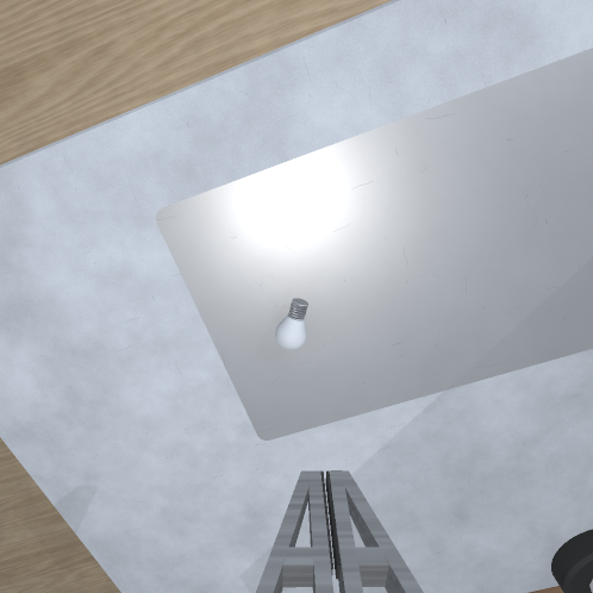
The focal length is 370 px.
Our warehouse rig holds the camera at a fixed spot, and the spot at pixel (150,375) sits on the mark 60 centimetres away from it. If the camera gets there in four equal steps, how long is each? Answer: That would be 15 centimetres.
